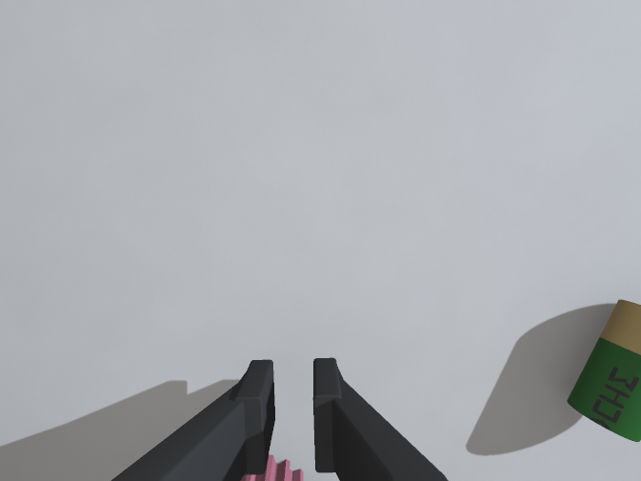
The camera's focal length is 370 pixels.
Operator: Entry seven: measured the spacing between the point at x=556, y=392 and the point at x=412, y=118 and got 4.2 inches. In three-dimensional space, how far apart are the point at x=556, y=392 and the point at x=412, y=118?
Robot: 4.2 inches
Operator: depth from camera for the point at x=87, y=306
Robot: 4.8 inches
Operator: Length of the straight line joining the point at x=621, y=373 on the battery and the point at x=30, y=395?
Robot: 7.5 inches
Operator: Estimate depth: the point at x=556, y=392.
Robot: 5.2 inches
